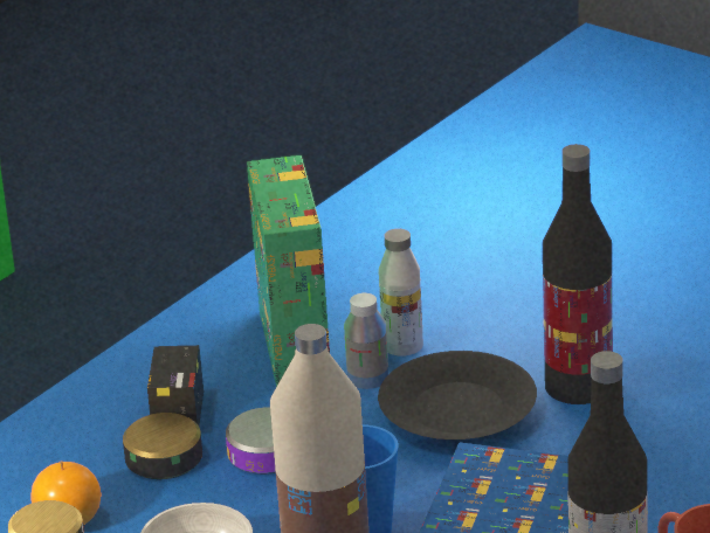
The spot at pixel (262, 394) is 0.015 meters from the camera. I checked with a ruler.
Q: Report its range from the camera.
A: 0.015 meters can't be right. It looks like about 3.03 meters.
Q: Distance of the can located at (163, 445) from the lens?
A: 2.9 meters
